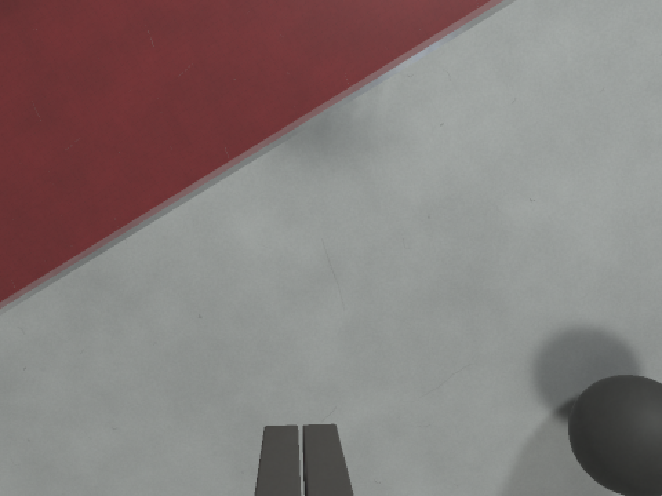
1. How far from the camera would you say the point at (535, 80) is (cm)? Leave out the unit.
23.7
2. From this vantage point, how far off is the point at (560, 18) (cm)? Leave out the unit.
23.1
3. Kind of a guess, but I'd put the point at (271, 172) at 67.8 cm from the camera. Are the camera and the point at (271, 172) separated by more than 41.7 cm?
Nope
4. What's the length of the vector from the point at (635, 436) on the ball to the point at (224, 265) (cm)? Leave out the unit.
15.9
